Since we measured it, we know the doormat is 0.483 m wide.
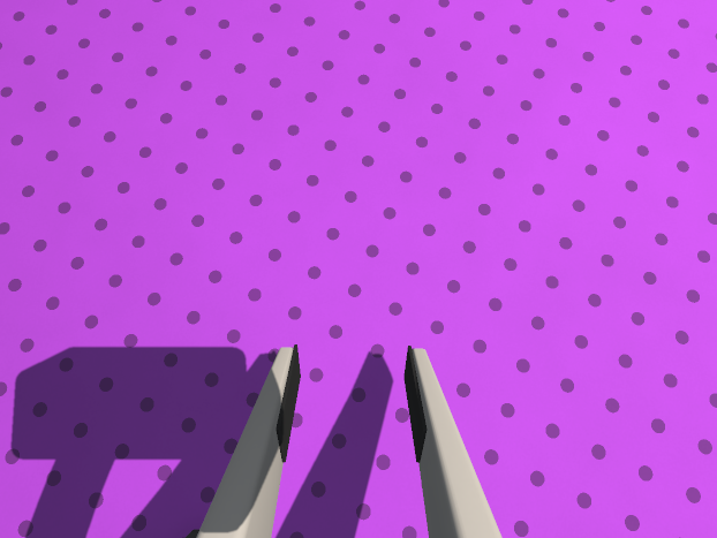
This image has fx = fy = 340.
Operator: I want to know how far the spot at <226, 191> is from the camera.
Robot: About 0.124 m.
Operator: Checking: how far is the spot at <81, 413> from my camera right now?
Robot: About 0.11 m.
